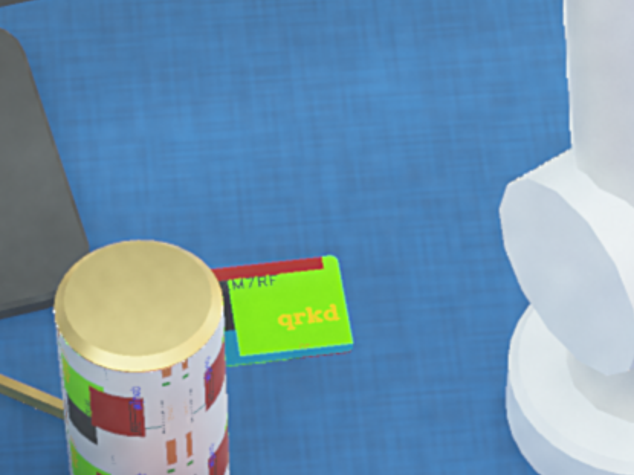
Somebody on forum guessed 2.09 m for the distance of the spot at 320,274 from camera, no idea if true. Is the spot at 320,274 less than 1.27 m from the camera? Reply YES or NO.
NO
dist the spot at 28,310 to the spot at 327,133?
0.17 m
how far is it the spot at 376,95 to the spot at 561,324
0.24 m
